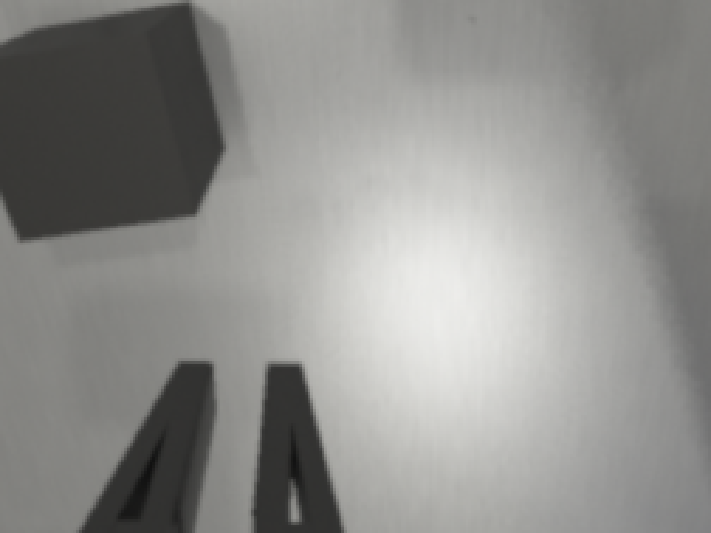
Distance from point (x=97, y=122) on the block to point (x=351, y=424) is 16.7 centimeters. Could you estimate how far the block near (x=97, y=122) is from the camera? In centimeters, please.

15.7 centimeters

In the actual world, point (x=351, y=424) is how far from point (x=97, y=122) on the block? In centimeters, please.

16.7 centimeters

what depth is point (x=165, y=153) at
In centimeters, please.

16.2 centimeters

